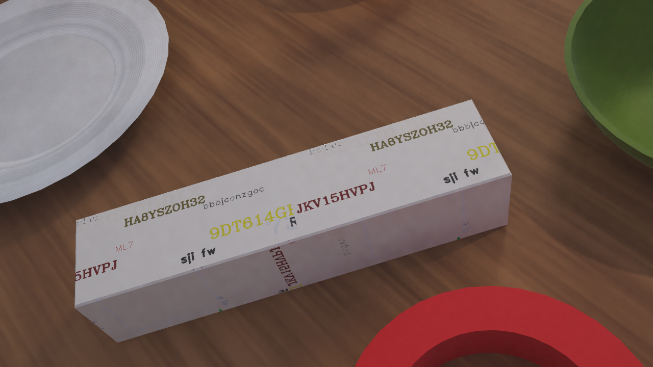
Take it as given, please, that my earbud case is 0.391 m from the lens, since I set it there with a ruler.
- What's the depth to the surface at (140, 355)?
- about 0.279 m
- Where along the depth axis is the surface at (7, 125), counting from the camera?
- about 0.379 m
